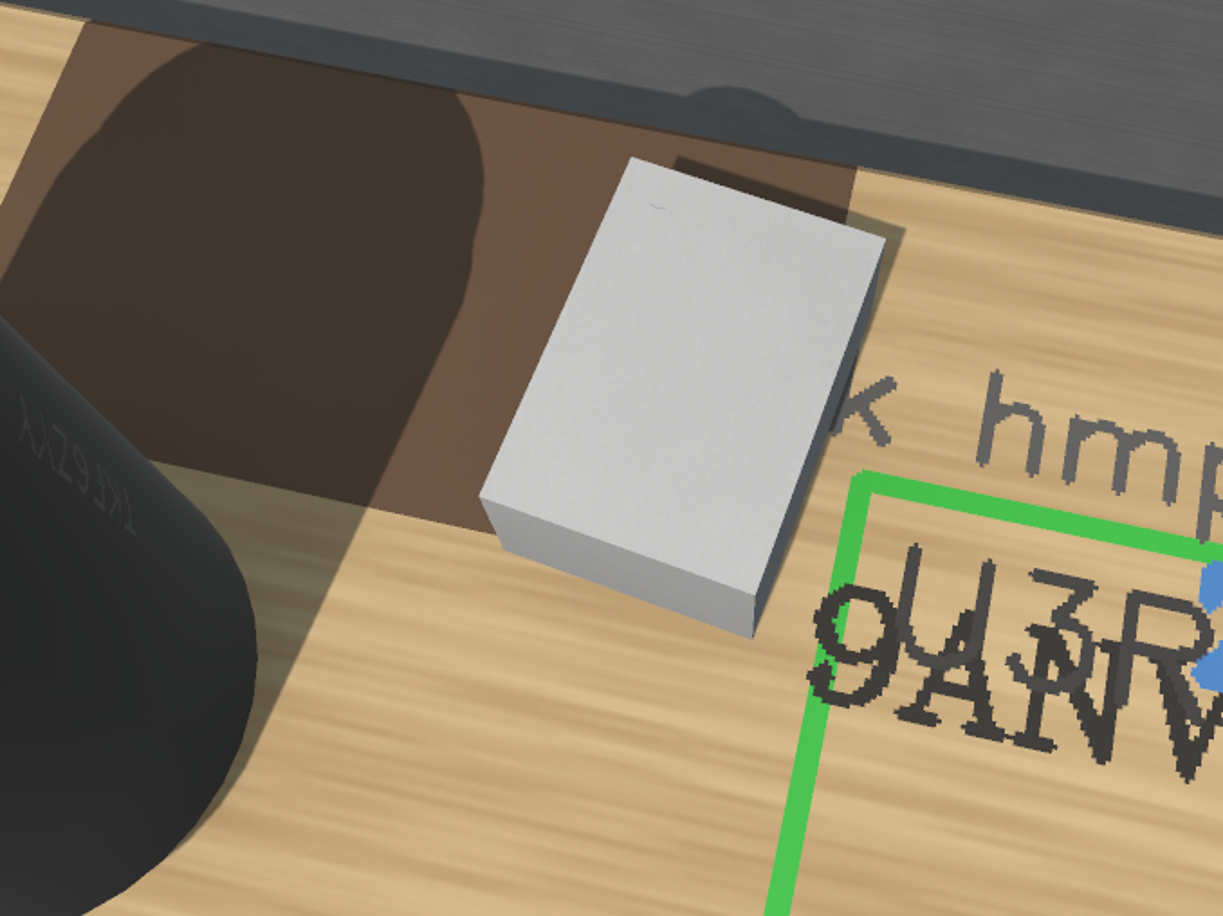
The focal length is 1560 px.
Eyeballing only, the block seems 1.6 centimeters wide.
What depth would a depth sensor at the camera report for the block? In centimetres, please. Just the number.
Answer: 22
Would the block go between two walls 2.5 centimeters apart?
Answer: no
